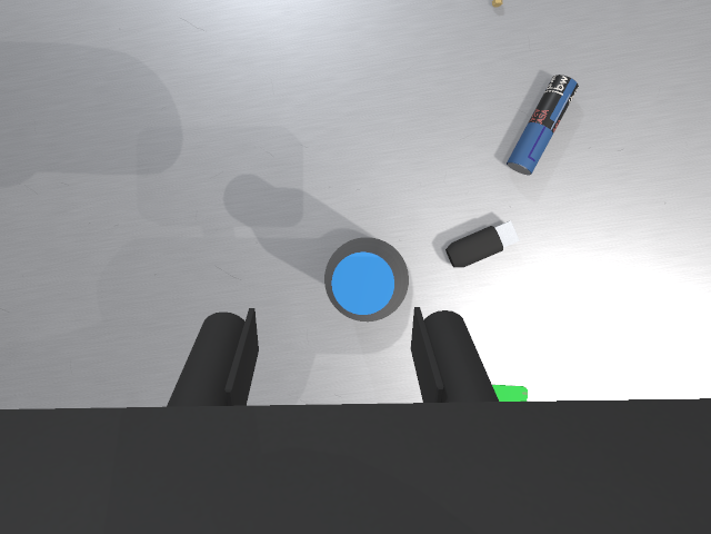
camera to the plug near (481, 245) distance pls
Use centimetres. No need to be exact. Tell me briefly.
Estimated at 31 cm.
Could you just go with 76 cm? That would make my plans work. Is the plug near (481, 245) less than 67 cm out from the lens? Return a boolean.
True
